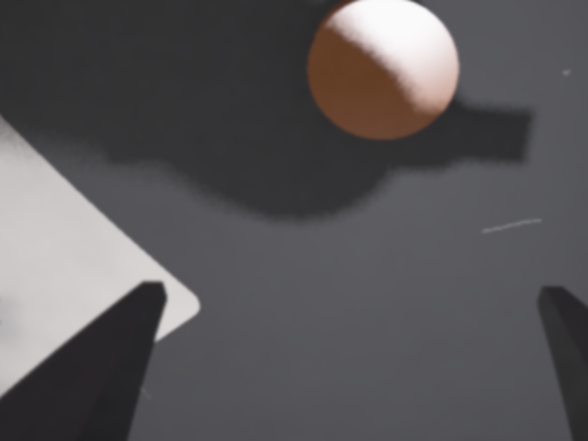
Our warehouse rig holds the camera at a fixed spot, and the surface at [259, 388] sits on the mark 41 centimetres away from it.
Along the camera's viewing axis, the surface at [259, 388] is 41 centimetres out.
